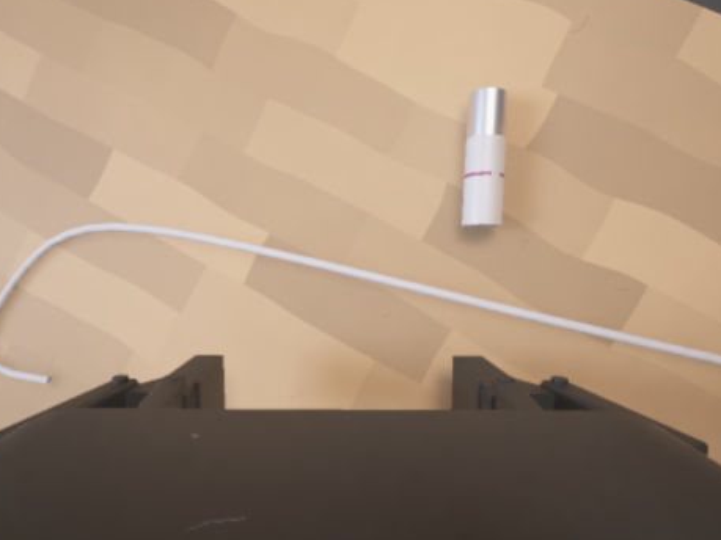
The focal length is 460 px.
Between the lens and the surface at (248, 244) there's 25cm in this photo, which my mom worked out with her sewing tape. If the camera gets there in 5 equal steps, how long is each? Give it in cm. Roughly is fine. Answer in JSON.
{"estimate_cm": 5}

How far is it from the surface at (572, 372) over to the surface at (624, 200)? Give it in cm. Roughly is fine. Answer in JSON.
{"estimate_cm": 9}

